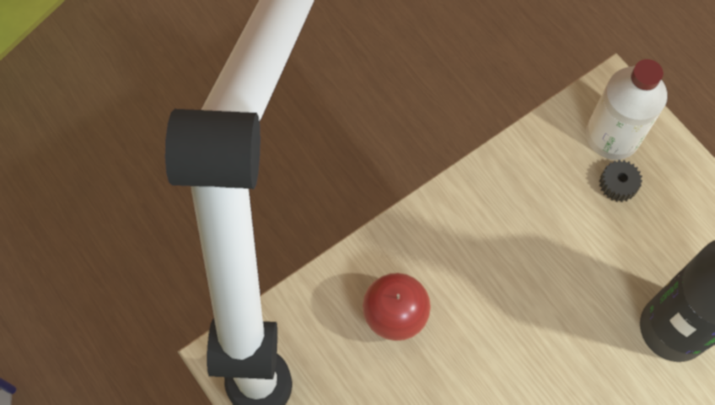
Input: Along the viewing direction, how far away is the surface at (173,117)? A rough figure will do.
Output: roughly 66 centimetres
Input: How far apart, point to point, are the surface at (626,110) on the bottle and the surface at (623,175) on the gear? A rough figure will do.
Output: roughly 10 centimetres
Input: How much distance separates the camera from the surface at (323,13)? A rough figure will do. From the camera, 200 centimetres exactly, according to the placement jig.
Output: 200 centimetres
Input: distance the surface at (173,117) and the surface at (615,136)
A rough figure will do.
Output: roughly 54 centimetres
